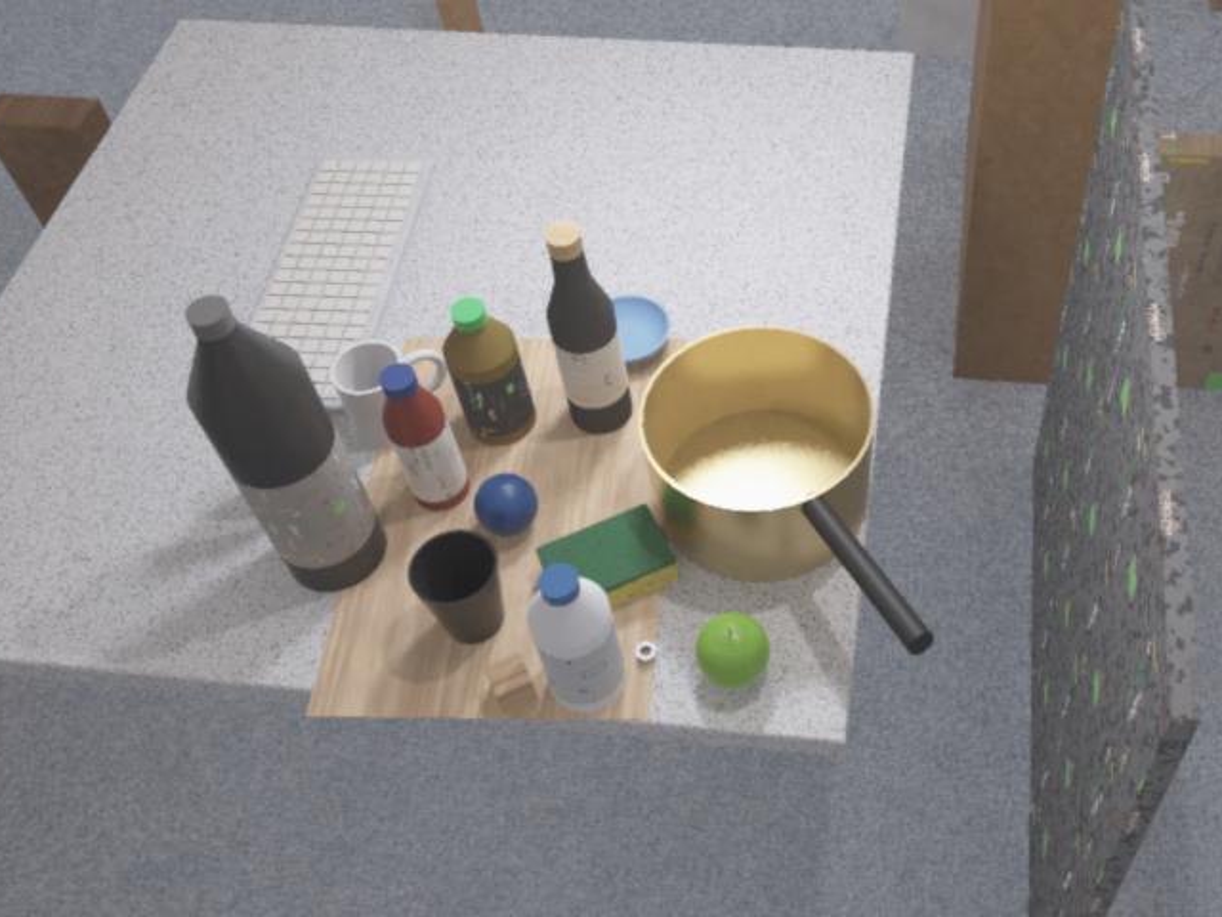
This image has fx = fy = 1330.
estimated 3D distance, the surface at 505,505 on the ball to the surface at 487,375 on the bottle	118 mm
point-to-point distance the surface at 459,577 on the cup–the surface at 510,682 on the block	117 mm
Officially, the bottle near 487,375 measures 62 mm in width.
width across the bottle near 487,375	62 mm
